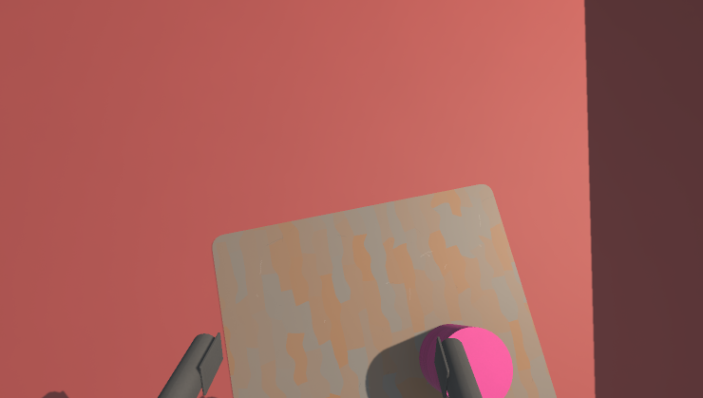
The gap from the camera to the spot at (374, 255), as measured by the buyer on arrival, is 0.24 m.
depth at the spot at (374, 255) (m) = 0.24
